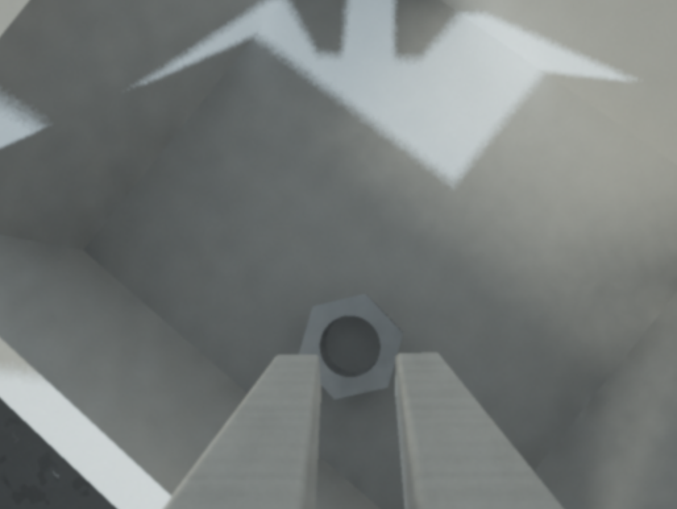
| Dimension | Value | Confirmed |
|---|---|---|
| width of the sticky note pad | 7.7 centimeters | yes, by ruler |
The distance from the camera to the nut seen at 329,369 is 15.5 centimeters.
